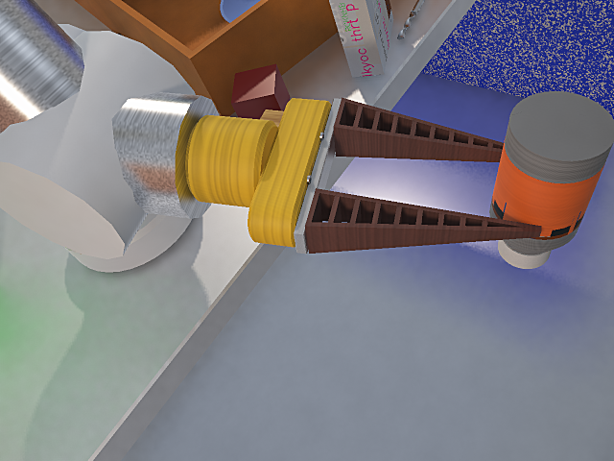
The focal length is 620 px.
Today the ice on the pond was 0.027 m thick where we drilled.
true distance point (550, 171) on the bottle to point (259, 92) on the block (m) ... 0.306
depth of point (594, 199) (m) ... 1.192
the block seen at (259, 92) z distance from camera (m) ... 0.535
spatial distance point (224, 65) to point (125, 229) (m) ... 0.251
